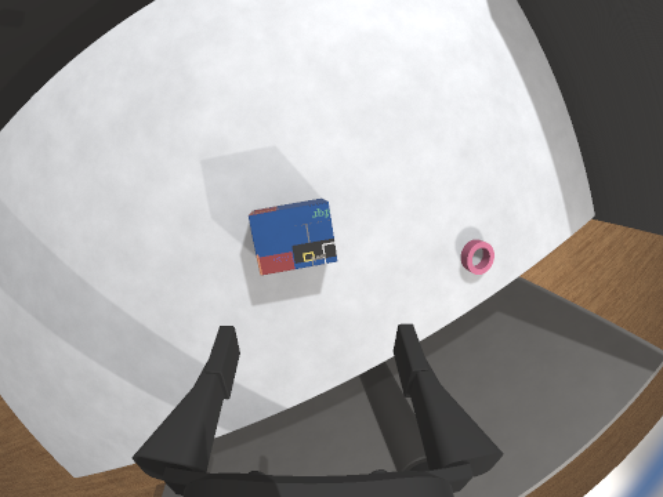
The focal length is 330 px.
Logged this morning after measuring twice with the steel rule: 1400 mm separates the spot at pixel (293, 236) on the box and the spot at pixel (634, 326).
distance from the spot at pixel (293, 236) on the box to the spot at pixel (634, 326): 1400 mm
